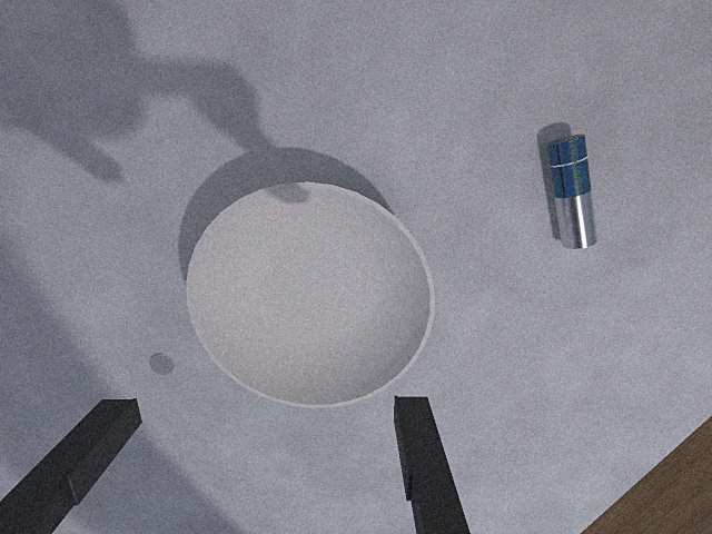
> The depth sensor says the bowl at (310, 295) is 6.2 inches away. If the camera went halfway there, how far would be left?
3.1 inches
